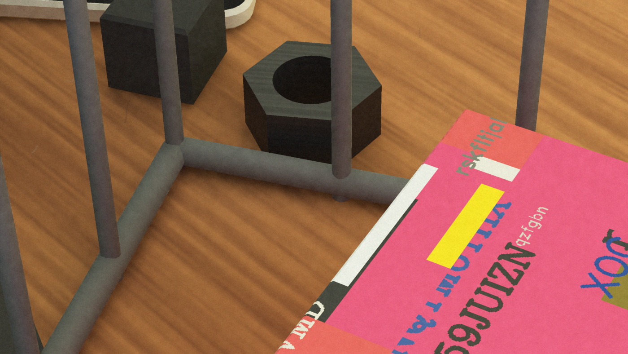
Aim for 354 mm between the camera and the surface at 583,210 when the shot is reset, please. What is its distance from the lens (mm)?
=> 361
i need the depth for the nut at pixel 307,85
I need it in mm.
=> 503
